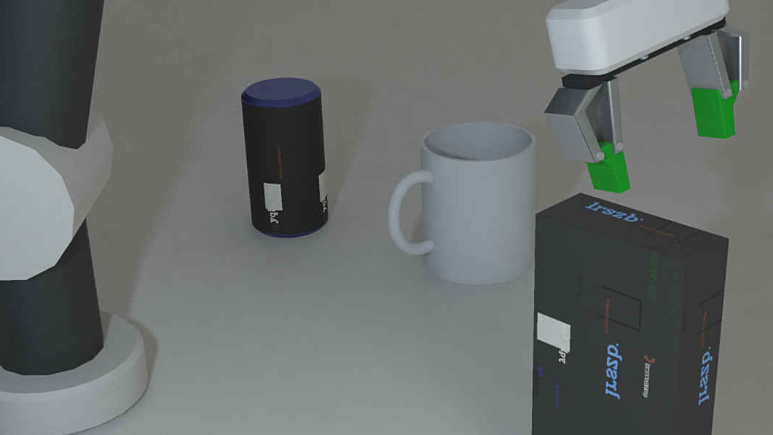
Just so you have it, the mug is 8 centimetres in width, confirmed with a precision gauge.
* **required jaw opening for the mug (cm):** 8
